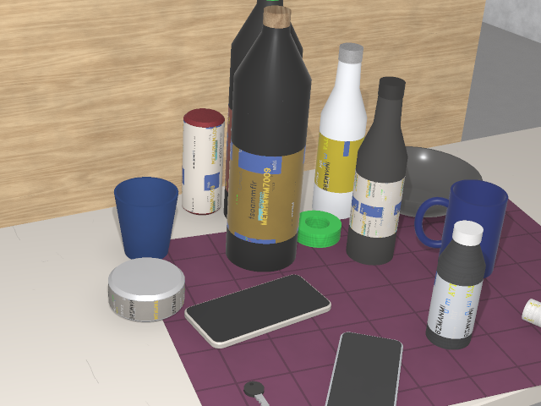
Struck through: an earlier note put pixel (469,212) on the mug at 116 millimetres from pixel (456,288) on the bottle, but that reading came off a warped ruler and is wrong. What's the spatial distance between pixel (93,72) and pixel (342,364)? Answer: The distance is about 663 millimetres.
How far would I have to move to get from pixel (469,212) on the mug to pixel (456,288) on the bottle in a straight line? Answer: That's roughly 150 millimetres.
